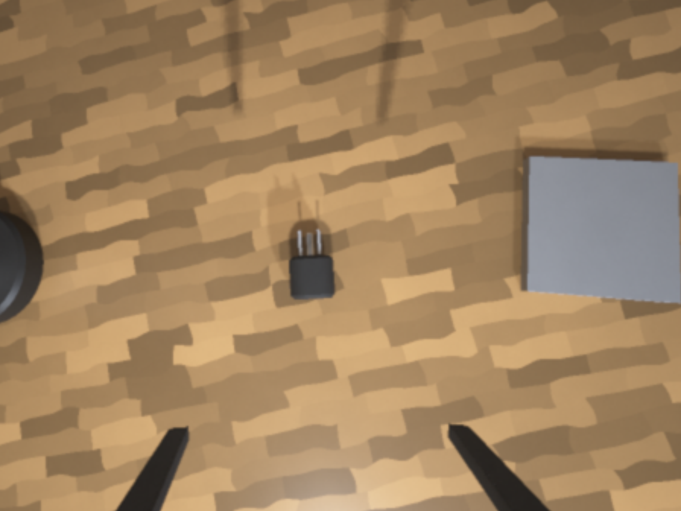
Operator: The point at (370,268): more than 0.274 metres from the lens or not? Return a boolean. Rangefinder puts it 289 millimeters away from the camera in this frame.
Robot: True.
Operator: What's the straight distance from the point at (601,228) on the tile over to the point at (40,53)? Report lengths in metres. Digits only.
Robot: 0.494
